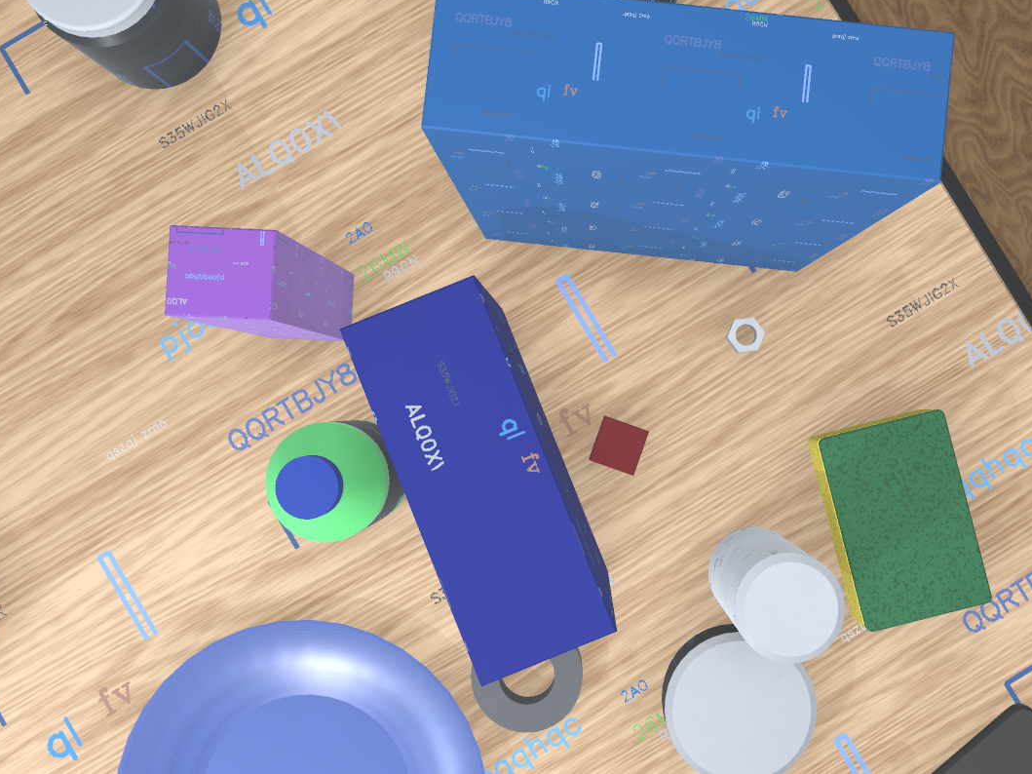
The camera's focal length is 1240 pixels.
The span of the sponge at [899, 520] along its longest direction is 11 centimetres.
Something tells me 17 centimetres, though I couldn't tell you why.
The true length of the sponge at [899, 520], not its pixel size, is 11 centimetres.
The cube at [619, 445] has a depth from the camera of 70 centimetres.
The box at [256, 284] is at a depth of 55 centimetres.
